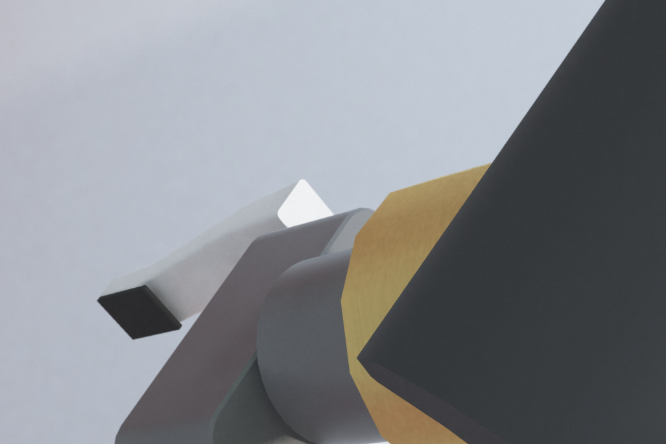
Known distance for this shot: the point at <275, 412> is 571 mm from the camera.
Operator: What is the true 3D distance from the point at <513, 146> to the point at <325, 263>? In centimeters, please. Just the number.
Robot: 11.5
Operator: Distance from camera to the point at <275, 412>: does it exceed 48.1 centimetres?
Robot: Yes.
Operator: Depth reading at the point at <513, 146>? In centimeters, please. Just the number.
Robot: 46.8
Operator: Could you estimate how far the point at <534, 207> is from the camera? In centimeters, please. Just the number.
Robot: 43.4
